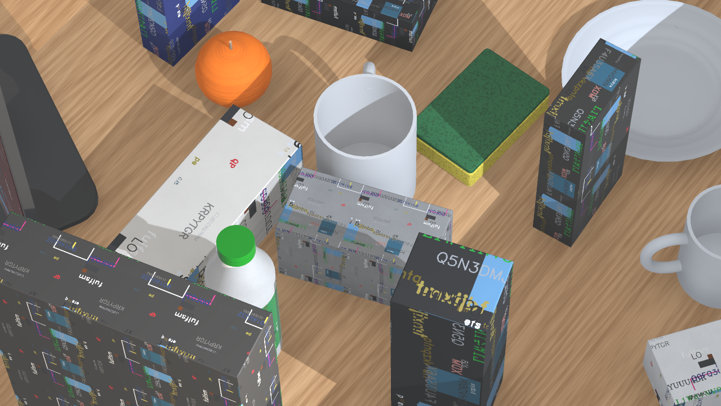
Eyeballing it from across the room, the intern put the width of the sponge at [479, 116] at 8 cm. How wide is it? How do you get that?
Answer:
Depth ≈ 183.7 cm
Endpoints: (448, 85), (510, 146)
Size in pixels = √((510 - 448)² + (146 - 85)²) = 87 px
Focal length ≈ 2080 px
True size = depth · size in pixels / focal length = 183.7 · 87 / 2080 = 7.7 cm
